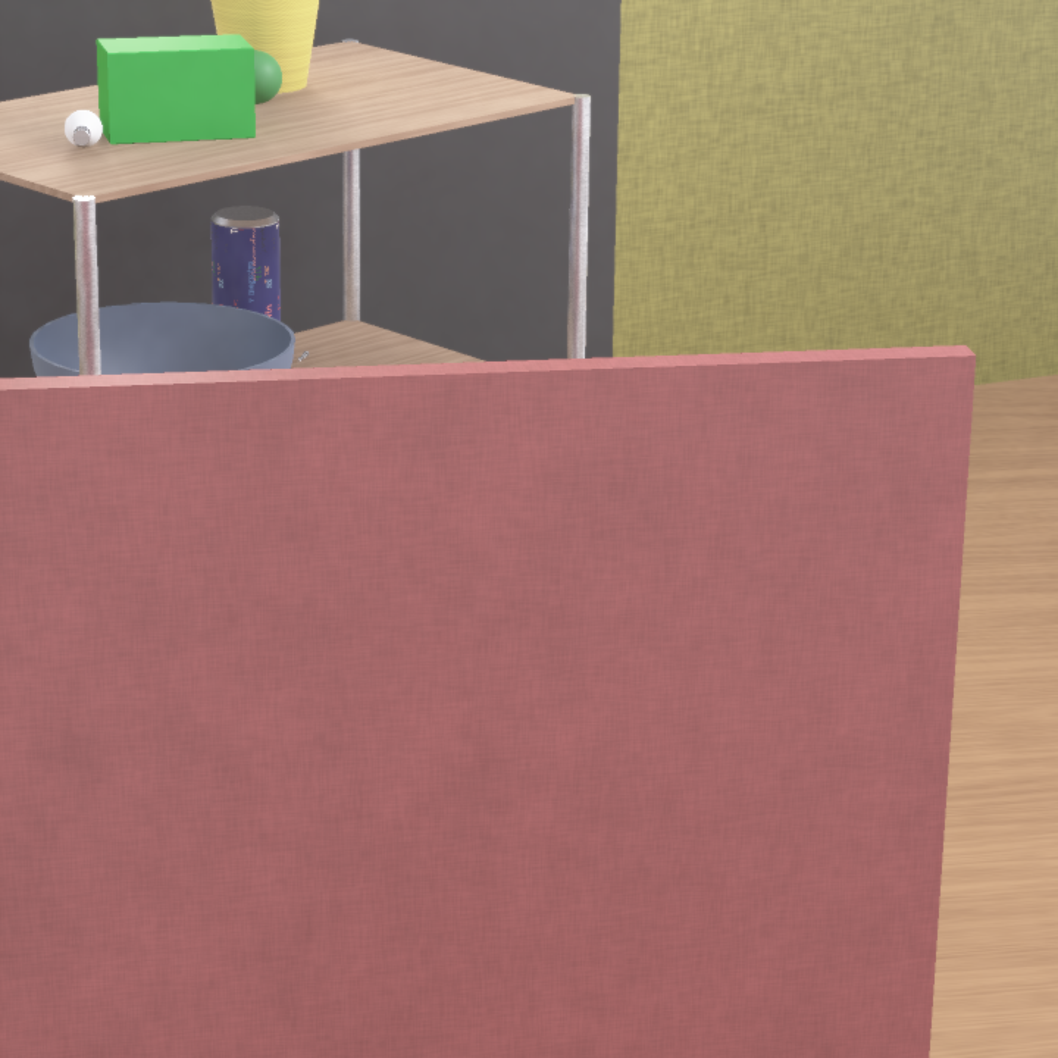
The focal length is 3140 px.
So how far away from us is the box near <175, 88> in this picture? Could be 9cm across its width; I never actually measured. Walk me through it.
Physical span ≈ 7.2 cm
Endpoints: (174, 38), (178, 140)
Span in the image = sqrt((178 - 174)^2 + (140 - 38)^2) = 102 px
Depth = focal length * physical span / span in the image = 3140 * 7.2 / 102 = 221.6 cm
